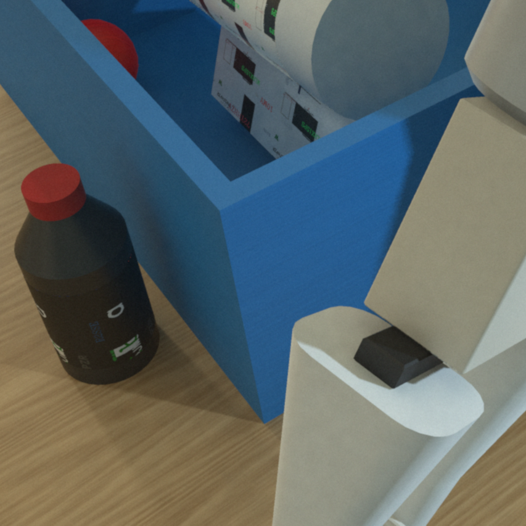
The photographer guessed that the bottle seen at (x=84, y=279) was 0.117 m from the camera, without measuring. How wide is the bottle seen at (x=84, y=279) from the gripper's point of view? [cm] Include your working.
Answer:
Distance from the camera: about 56.5 cm
Edge pixels: (31, 294), (134, 251)
Size in pixels = sqrt((134 - 31)^2 + (294 - 251)^2) = 112 px
Focal length: about 1040 px
True size = distance from the camera * size in pixels / focal length = 56.5 * 112 / 1040 = 6.1 cm
